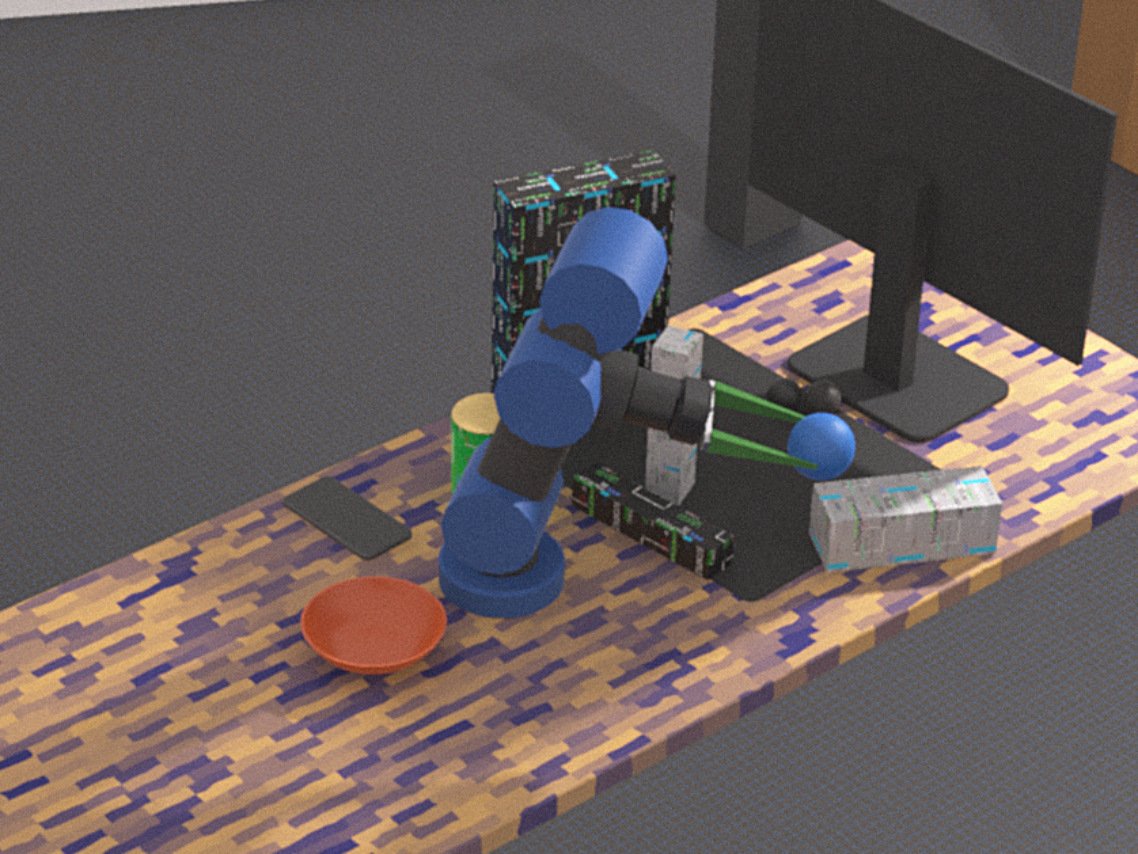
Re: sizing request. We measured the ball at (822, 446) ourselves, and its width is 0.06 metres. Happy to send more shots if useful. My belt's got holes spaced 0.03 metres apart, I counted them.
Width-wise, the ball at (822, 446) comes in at 0.06 metres.
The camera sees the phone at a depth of 3.54 metres.
